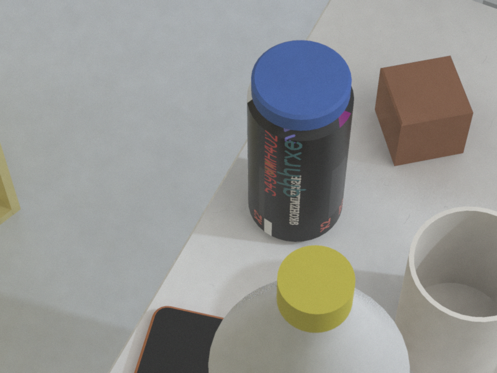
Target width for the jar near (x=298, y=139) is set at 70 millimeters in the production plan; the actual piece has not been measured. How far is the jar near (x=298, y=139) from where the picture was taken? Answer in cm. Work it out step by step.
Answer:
True span ≈ 6.4 cm
Edge pixels: (247, 140), (349, 140)
Apparent span = 349 - 247 = 102 px
Focal length ≈ 1220 px
Distance = focal length × true span / apparent span = 1220 × 6.4 / 102 = 76.5 cm
